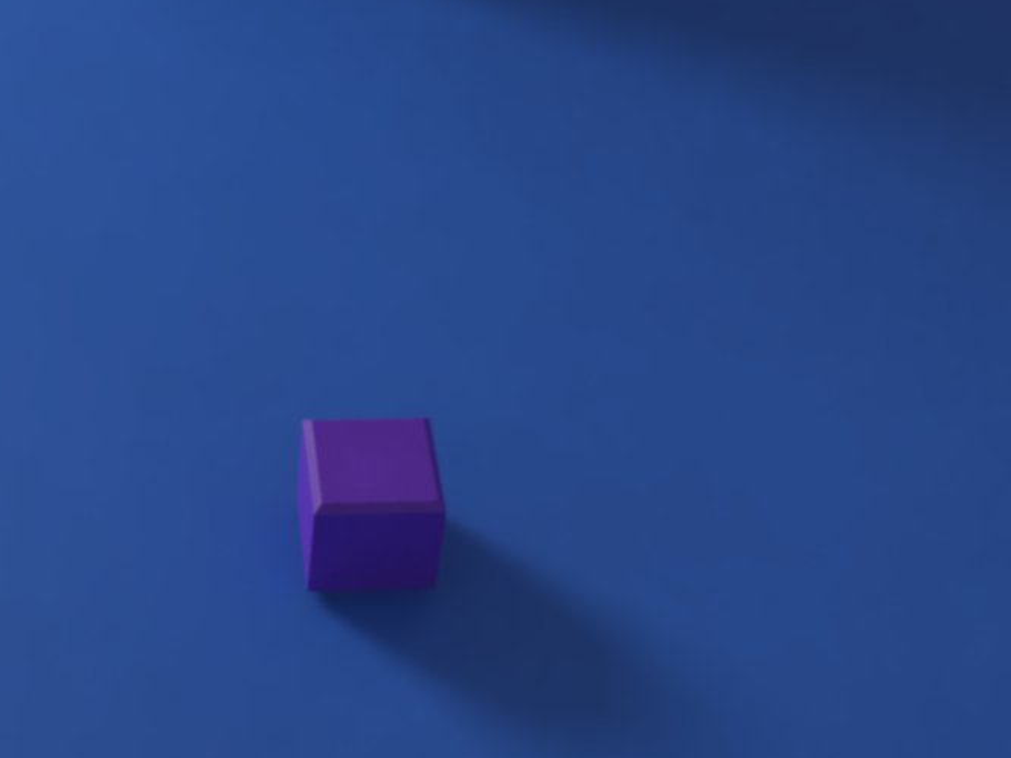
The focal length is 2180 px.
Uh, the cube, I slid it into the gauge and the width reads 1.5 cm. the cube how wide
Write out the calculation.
Real span: about 1.5 cm (your figure)
There's nothing to calculate: the width is 1.5 cm.
